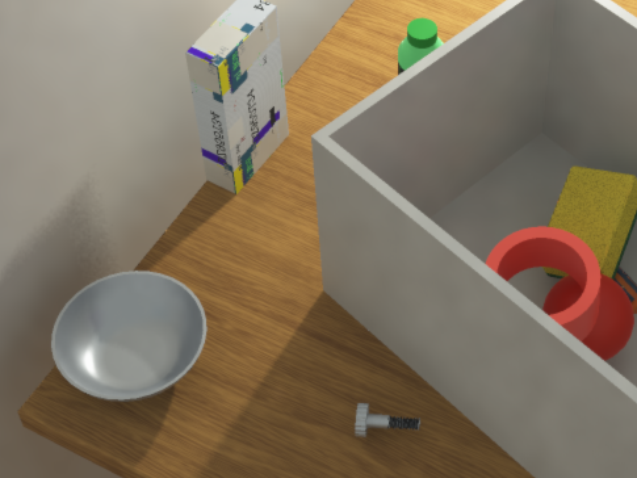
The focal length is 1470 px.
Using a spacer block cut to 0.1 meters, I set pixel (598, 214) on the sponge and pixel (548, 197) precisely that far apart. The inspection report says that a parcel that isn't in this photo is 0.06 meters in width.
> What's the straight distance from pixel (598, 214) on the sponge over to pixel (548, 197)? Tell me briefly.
Straight-line distance, pixel (598, 214) on the sponge to pixel (548, 197): 0.1 meters.
